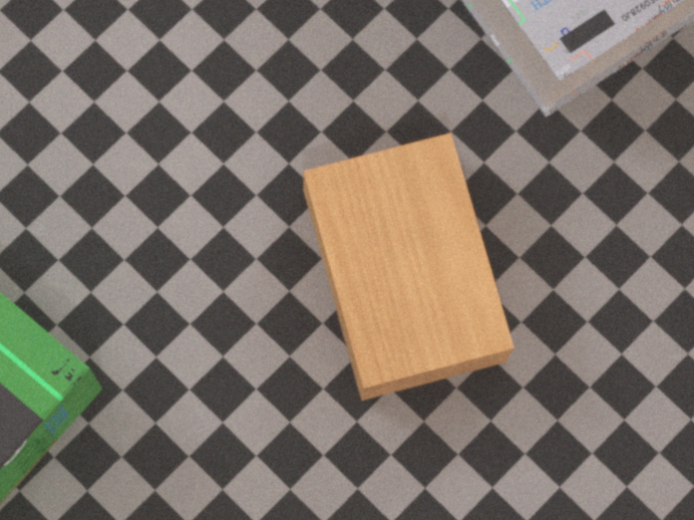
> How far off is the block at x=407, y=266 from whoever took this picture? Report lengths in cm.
55.9 cm
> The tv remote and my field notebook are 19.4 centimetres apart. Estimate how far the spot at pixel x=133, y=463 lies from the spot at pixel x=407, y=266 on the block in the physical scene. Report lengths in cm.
9.1 cm
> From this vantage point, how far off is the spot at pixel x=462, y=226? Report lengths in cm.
56.2 cm
